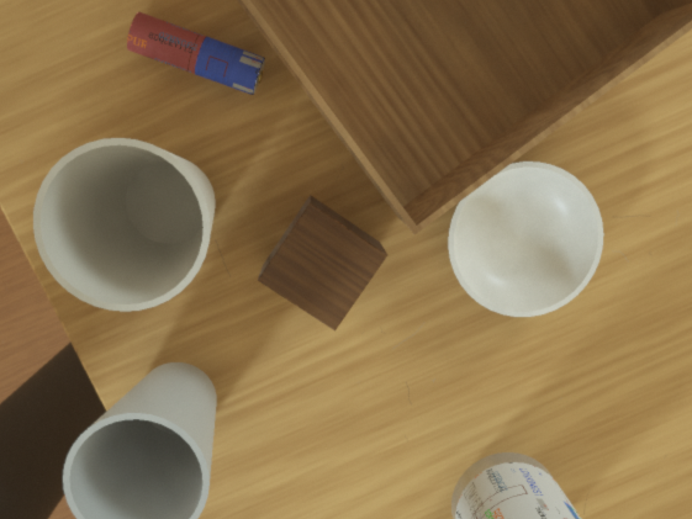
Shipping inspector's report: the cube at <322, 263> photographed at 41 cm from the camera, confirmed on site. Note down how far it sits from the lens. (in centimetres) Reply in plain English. The camera is 41 cm from the cube at <322, 263>.
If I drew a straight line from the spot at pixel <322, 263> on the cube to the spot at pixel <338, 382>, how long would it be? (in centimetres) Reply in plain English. It comes to 10 cm.
